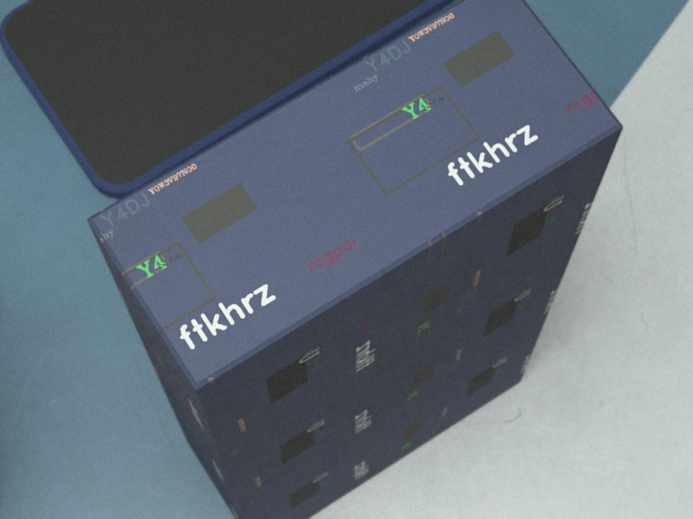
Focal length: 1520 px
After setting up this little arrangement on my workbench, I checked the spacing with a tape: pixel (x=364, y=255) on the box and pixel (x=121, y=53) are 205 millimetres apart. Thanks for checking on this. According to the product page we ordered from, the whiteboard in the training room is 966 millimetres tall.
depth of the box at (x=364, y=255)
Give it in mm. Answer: 242
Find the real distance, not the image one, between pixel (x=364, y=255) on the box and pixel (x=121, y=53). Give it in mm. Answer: 205
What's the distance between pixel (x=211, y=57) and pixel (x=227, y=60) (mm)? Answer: 4
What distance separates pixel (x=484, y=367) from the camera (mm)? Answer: 355
